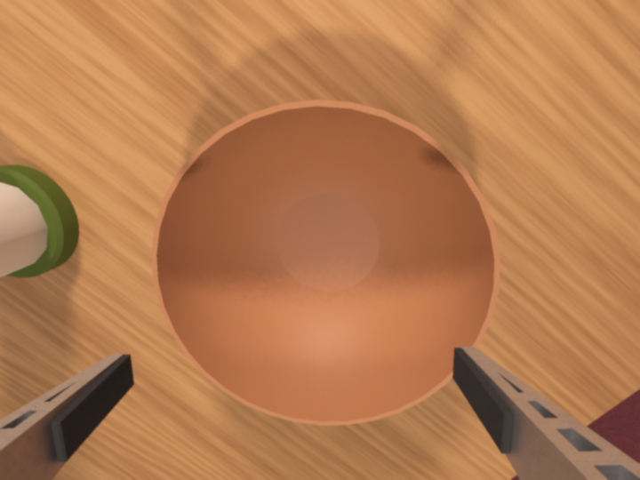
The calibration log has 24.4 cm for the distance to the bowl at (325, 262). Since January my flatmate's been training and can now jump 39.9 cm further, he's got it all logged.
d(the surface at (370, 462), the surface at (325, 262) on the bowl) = 17.9 cm.
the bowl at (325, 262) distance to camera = 24.4 cm.
